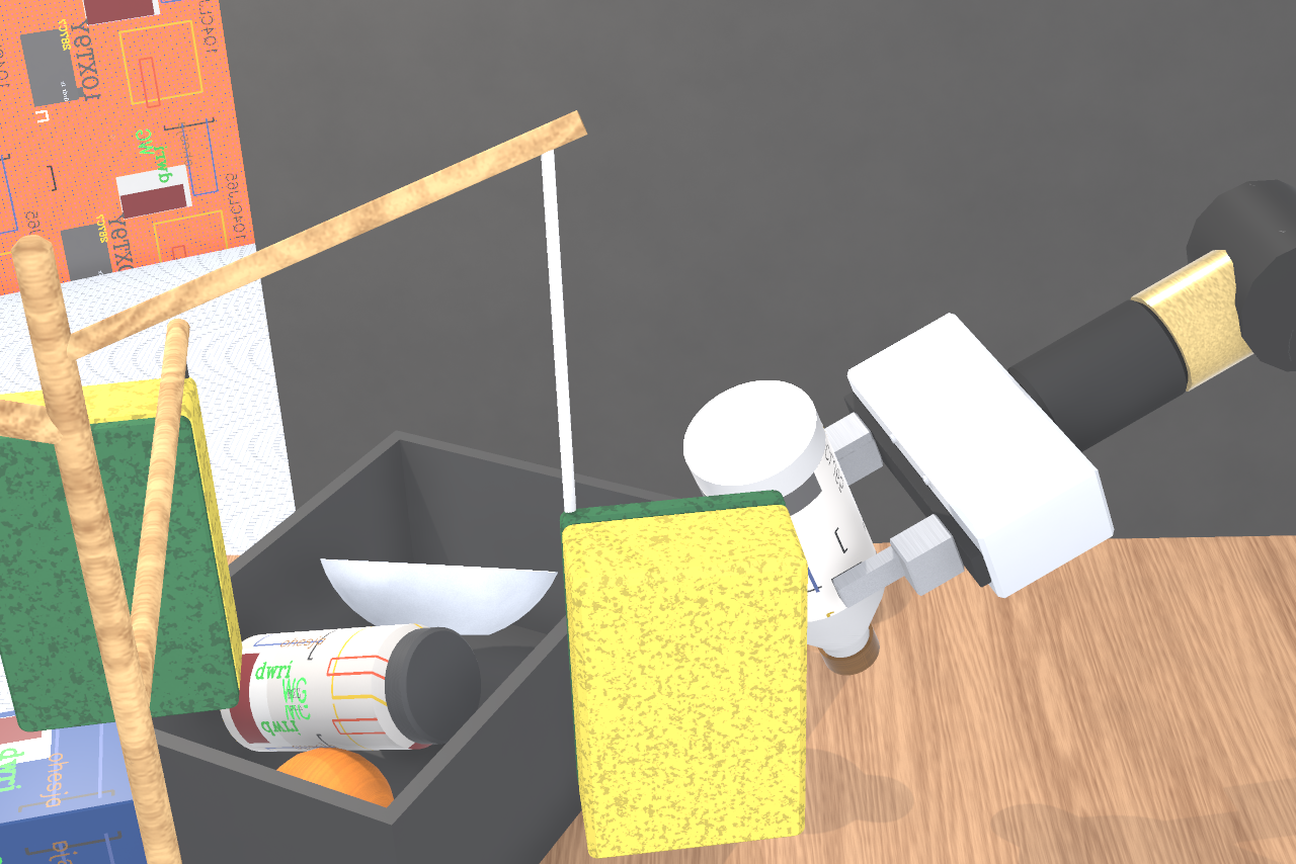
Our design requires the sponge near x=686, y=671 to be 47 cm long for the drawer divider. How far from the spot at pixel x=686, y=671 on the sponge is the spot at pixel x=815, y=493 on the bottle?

40.2 cm

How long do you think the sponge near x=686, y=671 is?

9 cm

